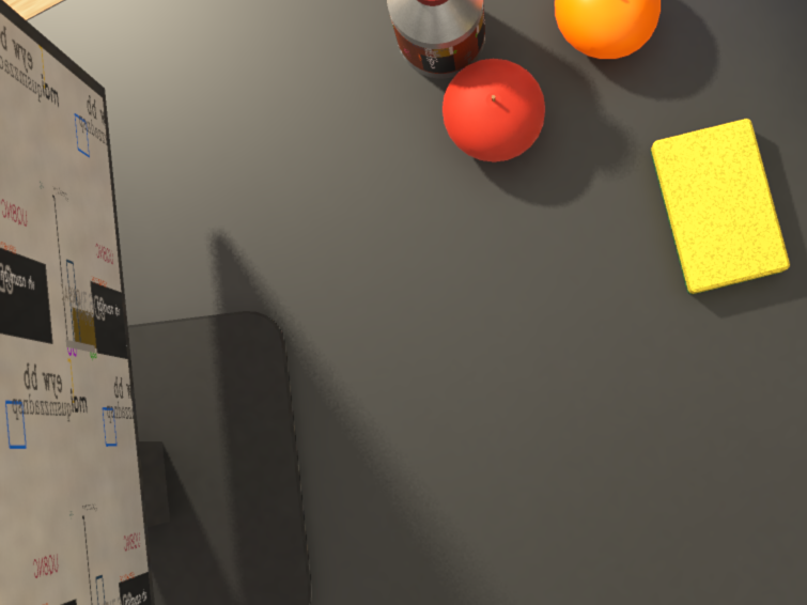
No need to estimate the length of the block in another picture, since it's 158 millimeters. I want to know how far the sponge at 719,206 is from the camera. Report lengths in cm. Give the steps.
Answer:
Physical size ≈ 10.9 cm
Opposite edges: (699, 130), (739, 282)
Size in the image = √((739 - 699)² + (282 - 130)²) = 157 px
Focal length ≈ 1550 px
Distance = focal length × physical size / size in the image = 1550 × 10.9 / 157 = 107.6 cm
